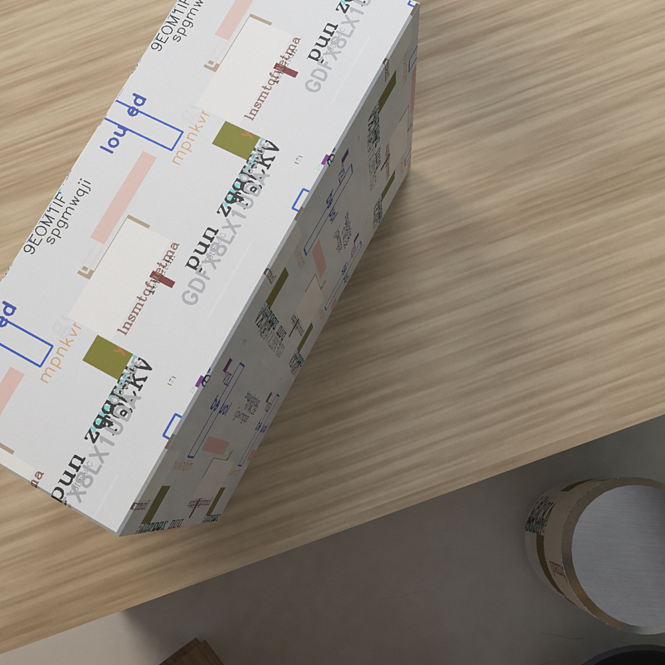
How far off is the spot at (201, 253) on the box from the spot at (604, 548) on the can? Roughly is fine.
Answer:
11 inches
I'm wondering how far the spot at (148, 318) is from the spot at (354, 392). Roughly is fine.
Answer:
4 inches
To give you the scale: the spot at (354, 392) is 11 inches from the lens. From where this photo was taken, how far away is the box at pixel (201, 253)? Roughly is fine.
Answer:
7 inches
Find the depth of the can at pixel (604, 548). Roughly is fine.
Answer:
14 inches
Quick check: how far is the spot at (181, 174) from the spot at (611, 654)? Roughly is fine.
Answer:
15 inches
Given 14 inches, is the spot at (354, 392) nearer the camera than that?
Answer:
Yep
